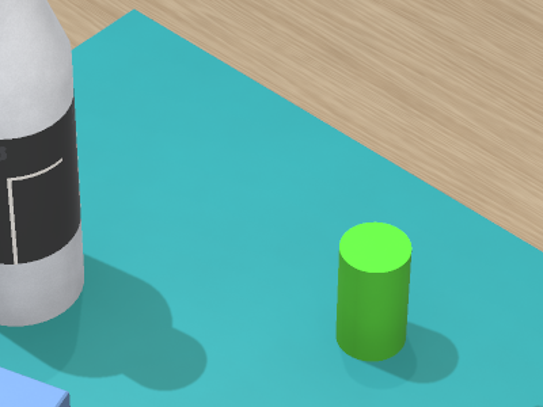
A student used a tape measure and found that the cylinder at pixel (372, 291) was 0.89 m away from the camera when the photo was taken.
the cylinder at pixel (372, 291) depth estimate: 0.89 m
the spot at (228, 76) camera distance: 1.03 m
